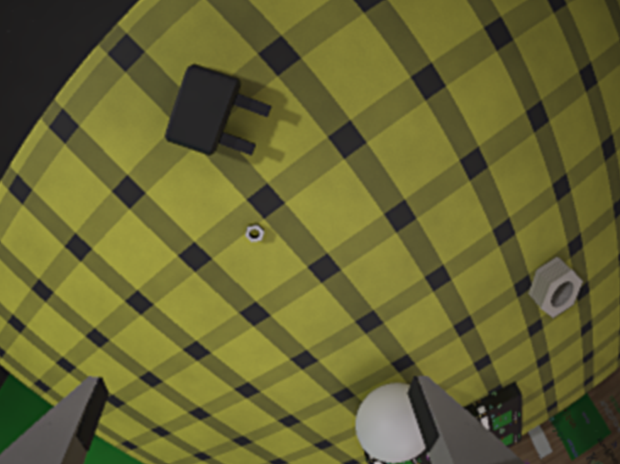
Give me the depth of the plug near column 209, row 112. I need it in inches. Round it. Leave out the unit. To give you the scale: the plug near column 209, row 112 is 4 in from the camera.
4
